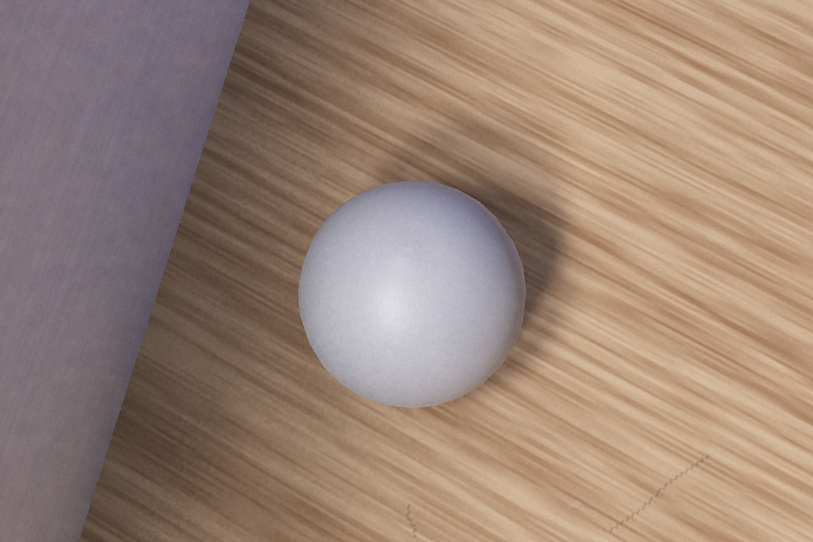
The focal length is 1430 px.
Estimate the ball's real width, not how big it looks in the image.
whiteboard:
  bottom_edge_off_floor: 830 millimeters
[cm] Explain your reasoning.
Depth ≈ 34.7 cm
Opposite edges: (299, 282), (524, 306)
Size in pixels = sqrt((524 - 299)^2 + (306 - 282)^2) = 226 px
Actual size = depth * size in pixels / focal length = 34.7 * 226 / 1430 = 5.5 cm
